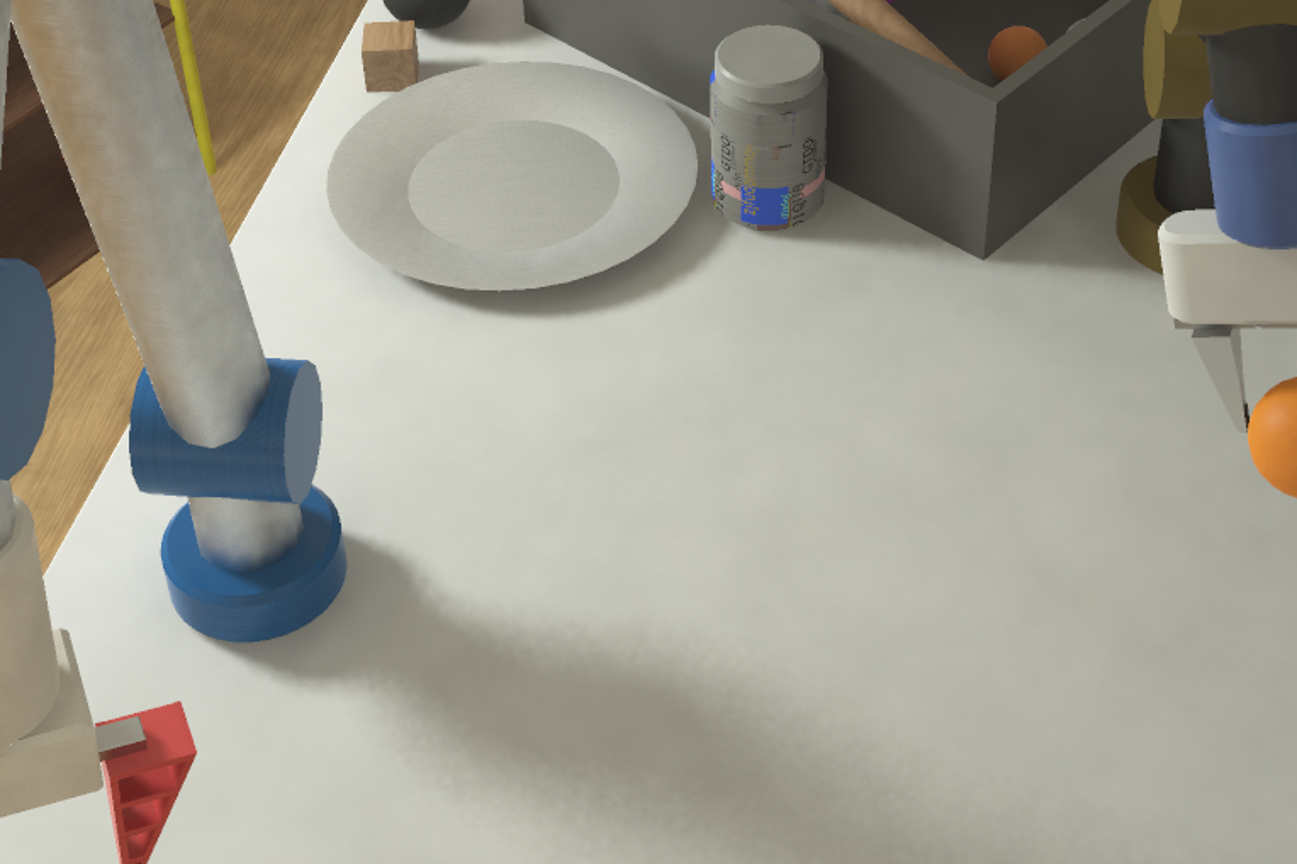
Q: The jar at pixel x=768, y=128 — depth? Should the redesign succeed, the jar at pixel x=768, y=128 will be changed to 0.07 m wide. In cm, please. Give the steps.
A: True size ≈ 6.9 cm
Edges: (712, 128), (825, 128)
Size in the image = 825 - 712 = 113 px
Focal length ≈ 2200 px
Depth = focal length · true size / size in the image = 2200 · 6.9 / 113 = 134.3 cm
